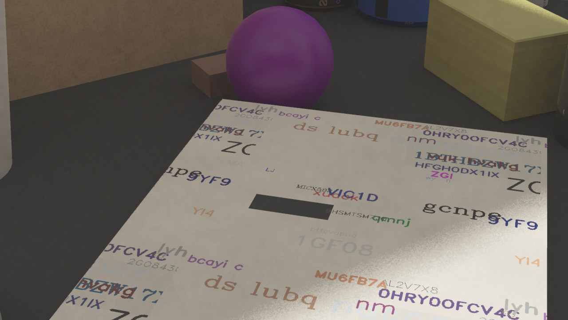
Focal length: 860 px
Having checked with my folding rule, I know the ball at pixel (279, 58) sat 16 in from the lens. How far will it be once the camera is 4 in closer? That comes to 12 in.
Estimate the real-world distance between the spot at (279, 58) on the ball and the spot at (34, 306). It comes to 6.5 in.
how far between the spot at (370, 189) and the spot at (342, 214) Straight line: 0.9 in.
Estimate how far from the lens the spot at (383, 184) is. The camera is 13.5 in from the spot at (383, 184).
